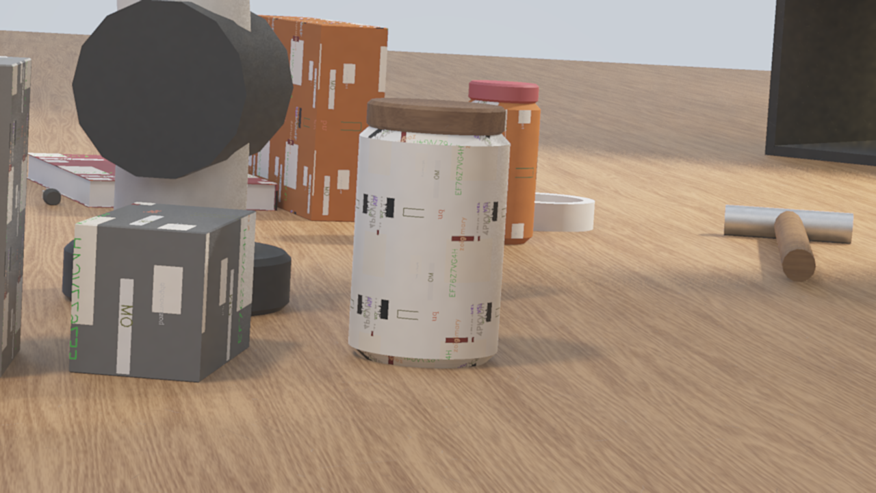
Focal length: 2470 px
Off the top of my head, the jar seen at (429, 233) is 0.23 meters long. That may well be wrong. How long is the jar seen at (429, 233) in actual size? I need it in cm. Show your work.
Depth: about 134.1 cm
Edges: (422, 367), (437, 100)
Size in pixels = sqrt((437 - 422)^2 + (367 - 100)^2) = 267 px
Real size = depth * size in pixels / focal length = 134.1 * 267 / 2470 = 14.5 cm
